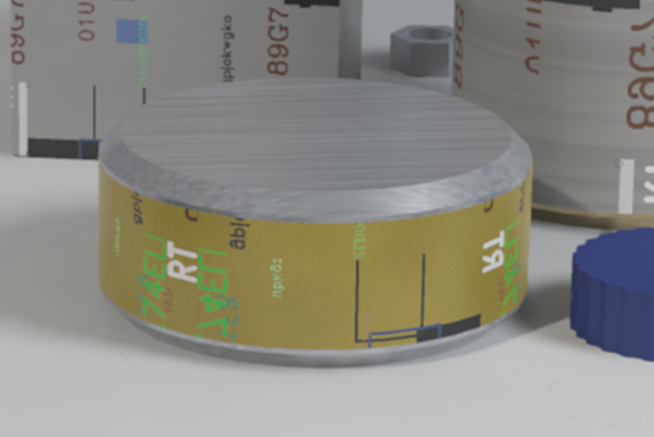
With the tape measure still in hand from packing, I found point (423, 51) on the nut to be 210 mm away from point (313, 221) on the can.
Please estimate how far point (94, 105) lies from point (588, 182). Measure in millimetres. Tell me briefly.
116 mm
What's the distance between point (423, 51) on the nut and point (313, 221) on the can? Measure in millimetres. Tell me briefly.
According to the information above, 210 mm.
